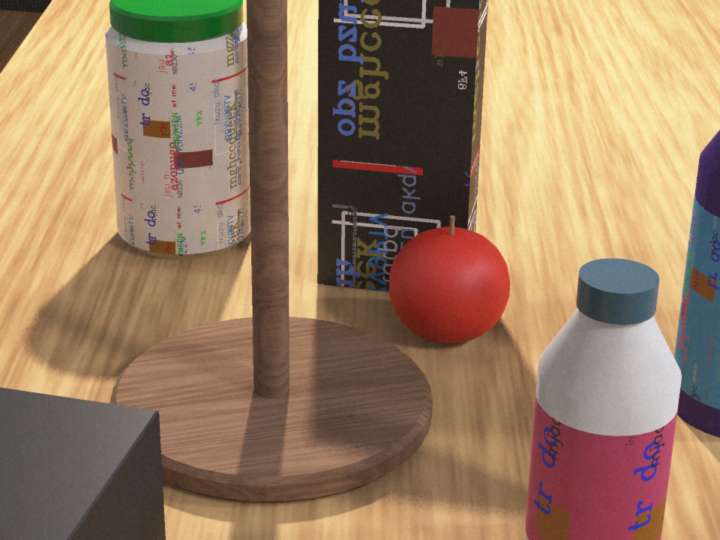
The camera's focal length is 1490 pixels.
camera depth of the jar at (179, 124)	83.1cm.
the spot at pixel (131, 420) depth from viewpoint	58.5cm.
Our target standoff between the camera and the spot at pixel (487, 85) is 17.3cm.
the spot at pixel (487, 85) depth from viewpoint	115.9cm.
